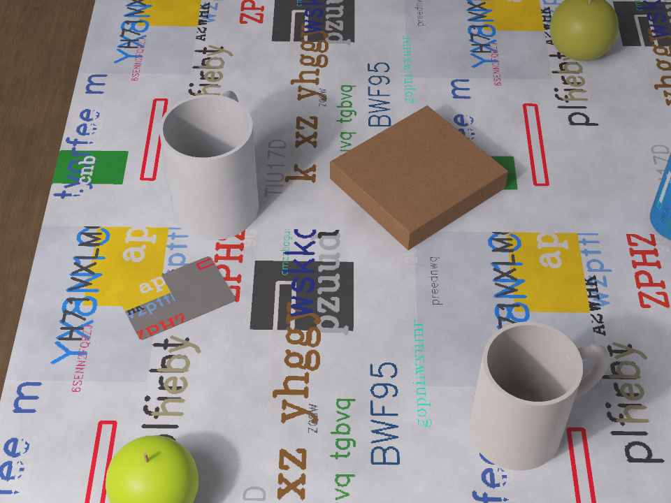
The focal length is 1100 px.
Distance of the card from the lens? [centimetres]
Depth: 91.7cm.
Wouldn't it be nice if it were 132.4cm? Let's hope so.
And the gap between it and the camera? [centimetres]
Around 91.7cm.
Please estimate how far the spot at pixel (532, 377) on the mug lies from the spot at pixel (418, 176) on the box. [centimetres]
I get 22.5cm.
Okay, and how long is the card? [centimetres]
8.5cm end to end.
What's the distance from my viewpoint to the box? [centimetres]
About 97.4cm from the camera.
